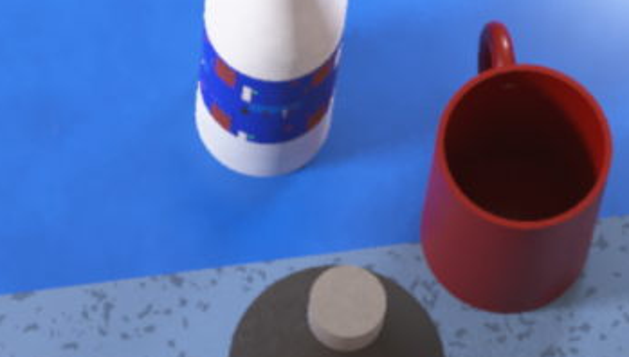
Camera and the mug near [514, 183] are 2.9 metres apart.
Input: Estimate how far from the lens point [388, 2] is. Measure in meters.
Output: 2.9 metres
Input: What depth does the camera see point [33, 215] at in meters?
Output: 2.9 metres
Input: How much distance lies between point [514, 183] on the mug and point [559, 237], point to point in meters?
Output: 0.1 metres
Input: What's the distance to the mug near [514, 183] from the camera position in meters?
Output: 2.9 metres
